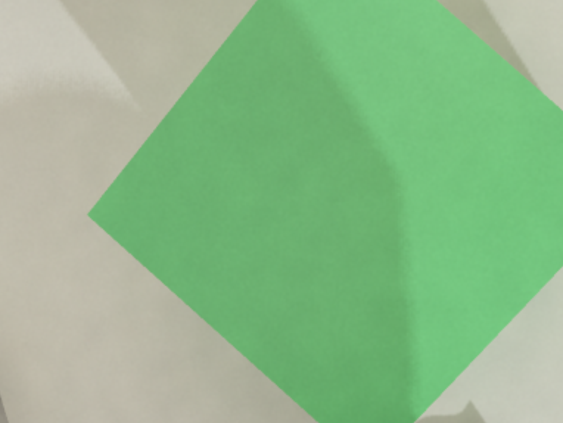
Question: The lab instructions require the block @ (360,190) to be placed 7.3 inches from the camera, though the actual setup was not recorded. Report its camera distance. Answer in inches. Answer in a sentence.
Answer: The camera sees the block @ (360,190) at a depth of 5.2 inches.

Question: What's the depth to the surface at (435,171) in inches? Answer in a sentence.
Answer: The depth at the surface at (435,171) is 5.1 inches.

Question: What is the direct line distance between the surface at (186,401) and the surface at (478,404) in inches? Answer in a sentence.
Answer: A straight line from the surface at (186,401) to the surface at (478,404) would be 2.8 inches long.

